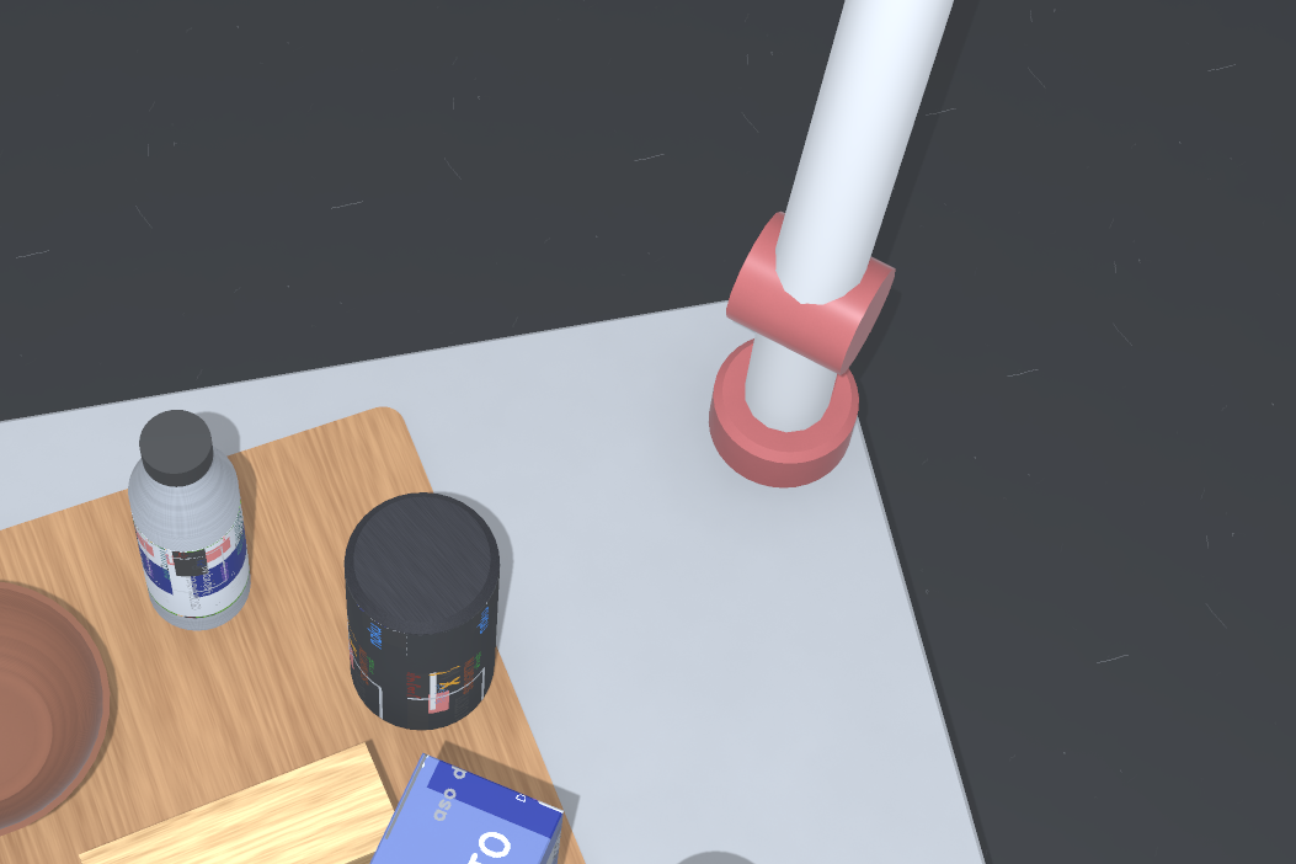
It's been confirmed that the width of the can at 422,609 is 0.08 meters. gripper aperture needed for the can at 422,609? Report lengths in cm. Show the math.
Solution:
Actual size ~ 8.0 cm (as stated)
There's nothing to calculate: the width is 8.0 cm.
